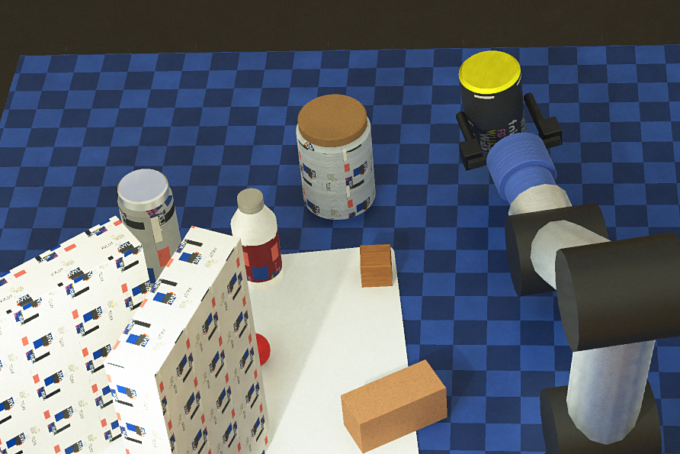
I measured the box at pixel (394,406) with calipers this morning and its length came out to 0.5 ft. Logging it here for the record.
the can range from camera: 9 ft.
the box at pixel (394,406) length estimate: 0.5 ft.
